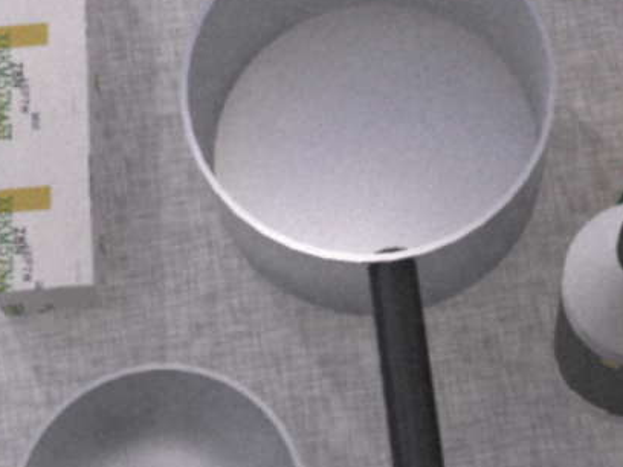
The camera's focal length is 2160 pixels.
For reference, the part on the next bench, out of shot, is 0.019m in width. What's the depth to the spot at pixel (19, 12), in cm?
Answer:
105.8
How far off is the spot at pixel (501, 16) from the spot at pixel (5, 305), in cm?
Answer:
27.2
